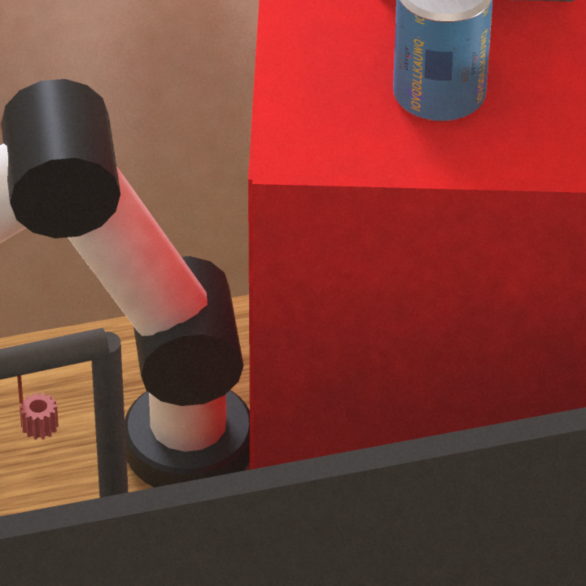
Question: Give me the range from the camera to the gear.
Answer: 2.38m

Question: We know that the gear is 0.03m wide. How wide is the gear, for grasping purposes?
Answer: 0.03m

